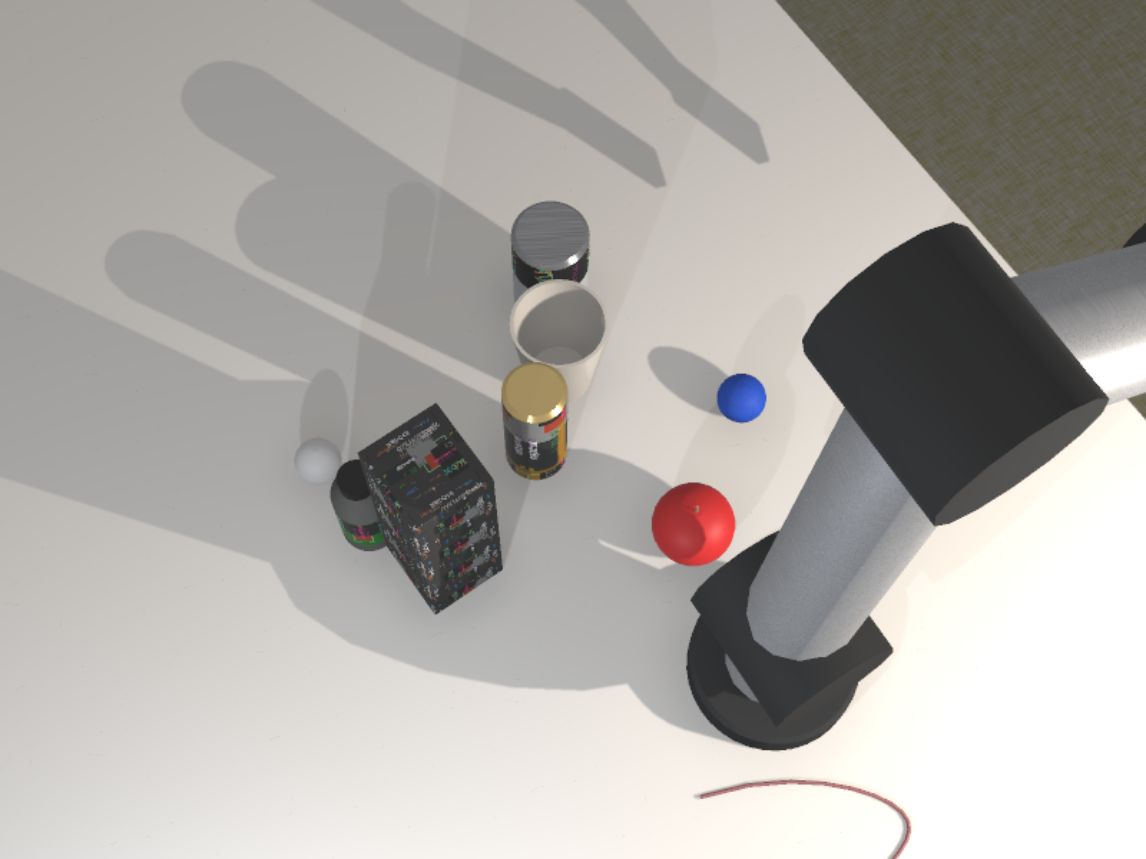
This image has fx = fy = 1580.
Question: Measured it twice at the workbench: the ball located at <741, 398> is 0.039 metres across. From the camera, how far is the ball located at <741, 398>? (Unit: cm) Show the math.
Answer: Real size ~ 3.9 cm, as given
Edge pixels: (716, 398), (765, 398)
Size in pixels = 765 - 716 = 49 px
Depth = focal length * real size / size in pixels = 1580 * 3.9 / 49 = 125.8 cm
